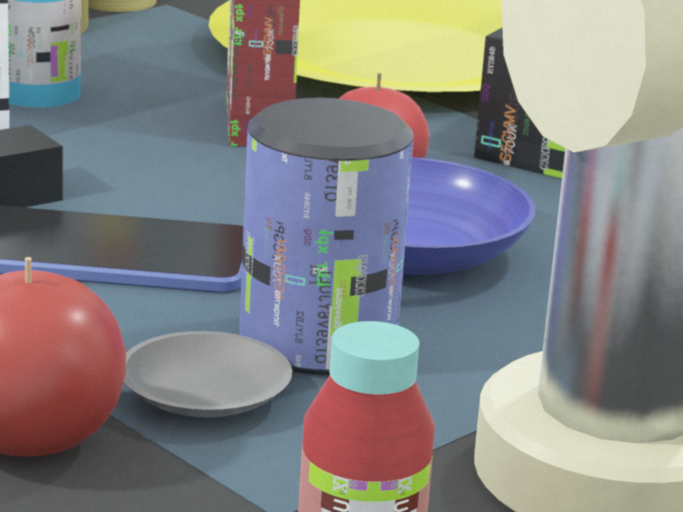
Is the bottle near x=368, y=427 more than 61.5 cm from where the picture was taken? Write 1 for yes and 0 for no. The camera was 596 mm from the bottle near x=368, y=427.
0
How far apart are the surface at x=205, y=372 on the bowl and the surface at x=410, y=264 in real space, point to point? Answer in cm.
About 13.5 cm
